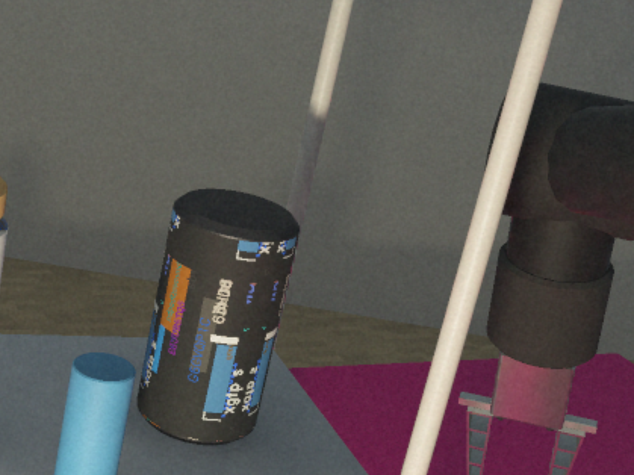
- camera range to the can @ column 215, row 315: 56.3 cm
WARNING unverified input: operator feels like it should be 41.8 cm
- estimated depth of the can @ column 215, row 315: 56.3 cm
